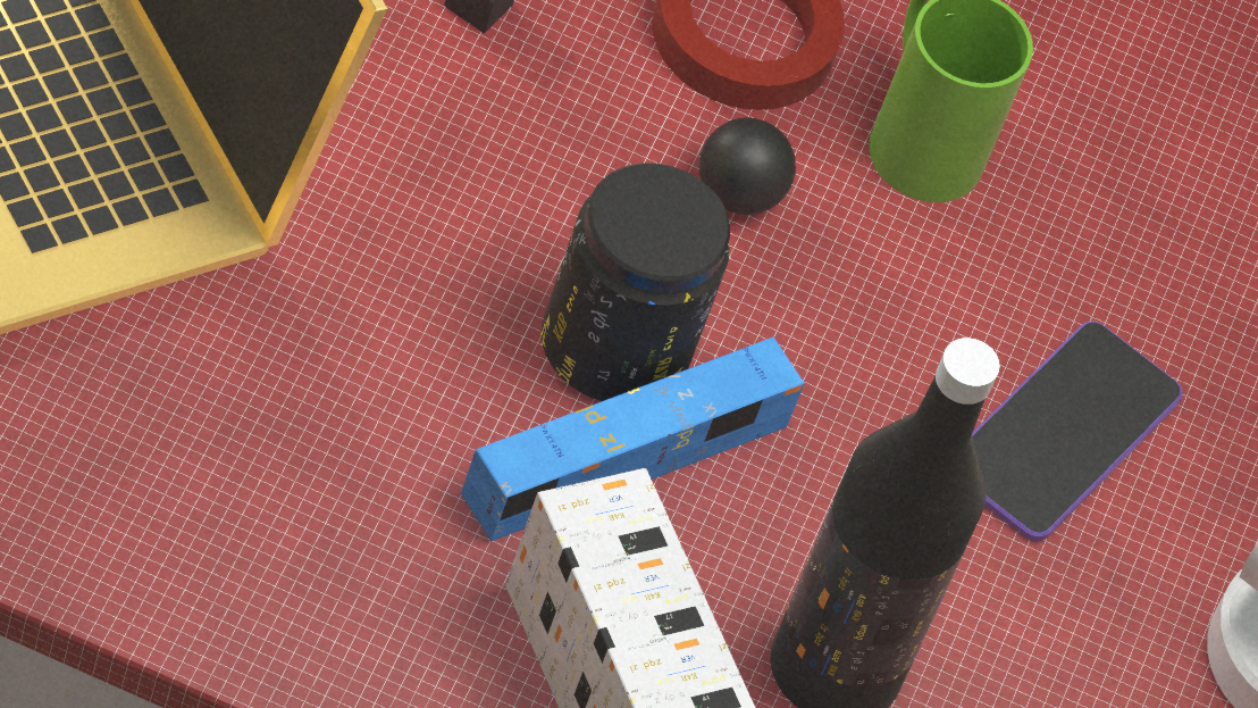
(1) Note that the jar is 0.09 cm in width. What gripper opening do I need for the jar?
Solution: It looks closer to 0.09 m, so I'd double-check that 0.09 cm.
